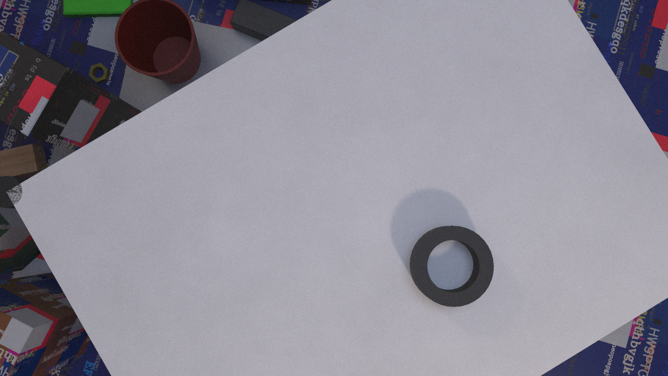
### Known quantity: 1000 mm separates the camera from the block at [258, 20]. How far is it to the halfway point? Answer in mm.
500 mm

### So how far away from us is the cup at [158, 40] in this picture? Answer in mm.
1025 mm

